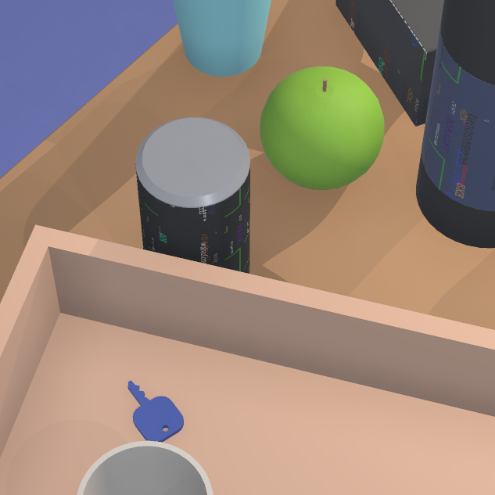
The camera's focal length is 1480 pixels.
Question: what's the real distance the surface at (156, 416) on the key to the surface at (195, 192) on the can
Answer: About 14.2 cm.

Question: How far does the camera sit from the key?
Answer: About 87.8 cm.

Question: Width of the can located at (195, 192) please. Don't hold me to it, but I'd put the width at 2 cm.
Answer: About 6.4 cm.

